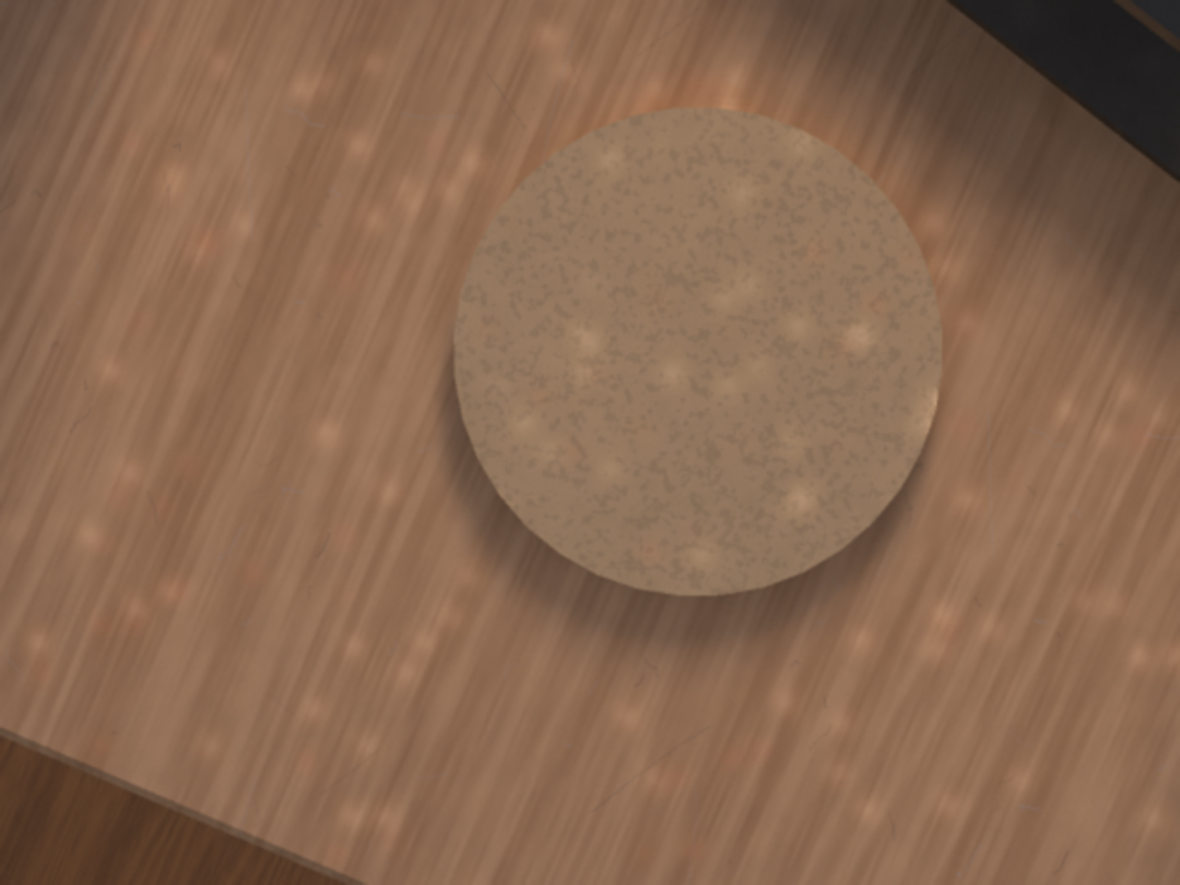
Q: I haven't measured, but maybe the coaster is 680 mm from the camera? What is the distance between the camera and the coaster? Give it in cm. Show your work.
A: True size ≈ 9.7 cm
Edges: (454, 351), (941, 351)
Size in the image = 941 - 454 = 487 px
Focal length ≈ 3900 px
Depth = focal length · true size / size in the image = 3900 · 9.7 / 487 = 77.7 cm
